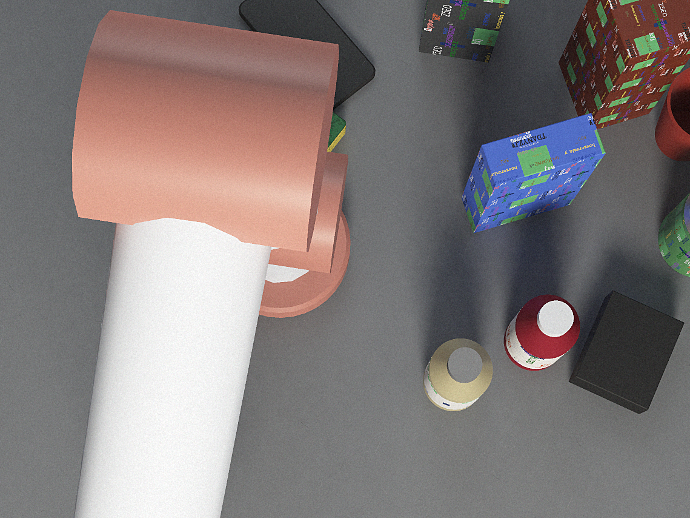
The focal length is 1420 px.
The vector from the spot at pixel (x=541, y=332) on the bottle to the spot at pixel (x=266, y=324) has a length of 0.276 metres.
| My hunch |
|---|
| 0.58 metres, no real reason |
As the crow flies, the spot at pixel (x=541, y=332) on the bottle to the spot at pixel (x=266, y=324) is 0.276 metres.
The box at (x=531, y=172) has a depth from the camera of 1.212 metres.
